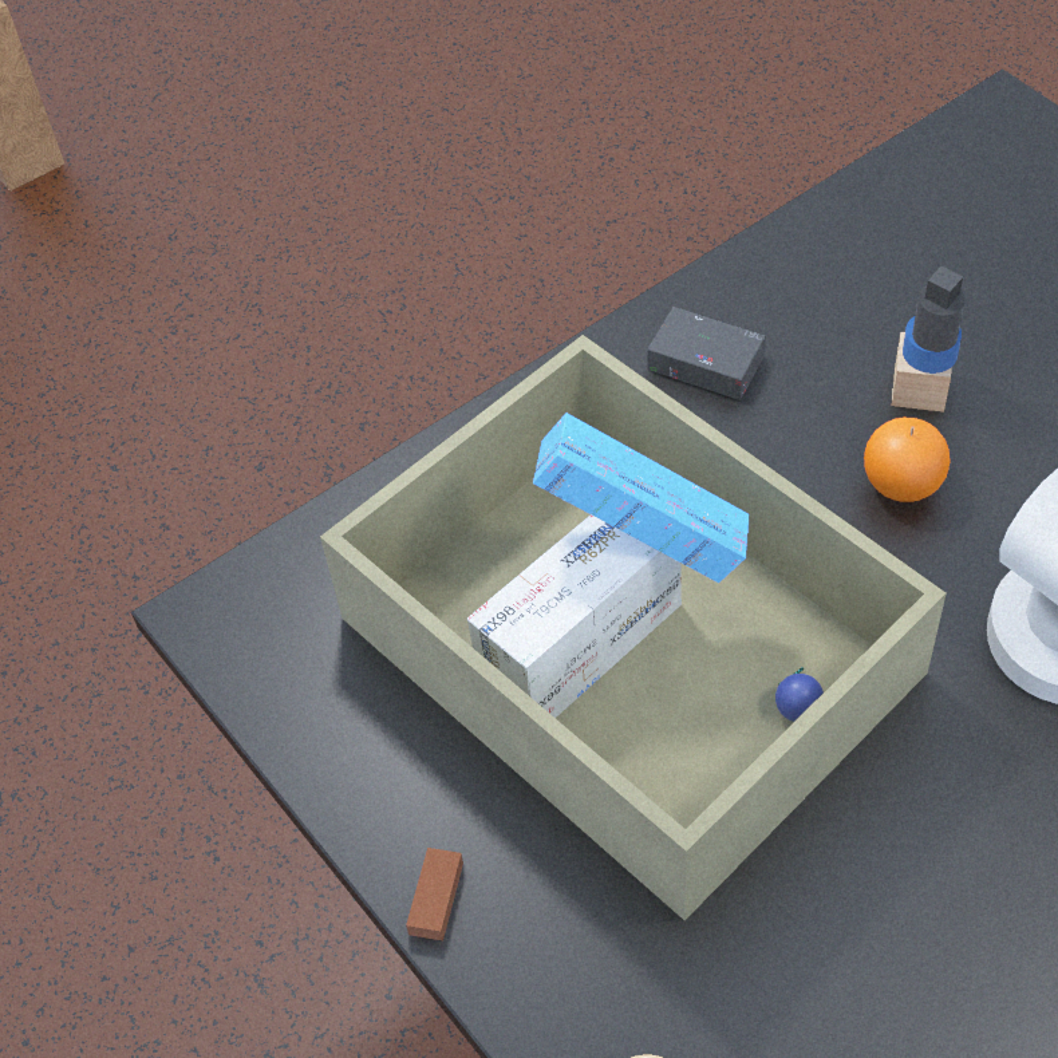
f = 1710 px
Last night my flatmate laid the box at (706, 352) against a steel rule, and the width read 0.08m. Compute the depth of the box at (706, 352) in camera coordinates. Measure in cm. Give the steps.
Actual size ≈ 8.0 cm, as given
Edges: (694, 385), (716, 320)
Size in the image = sqrt((716 - 694)^2 + (385 - 320)^2) = 69 px
Depth = focal length * actual size / size in the image = 1710 * 8.0 / 69 = 198.3 cm
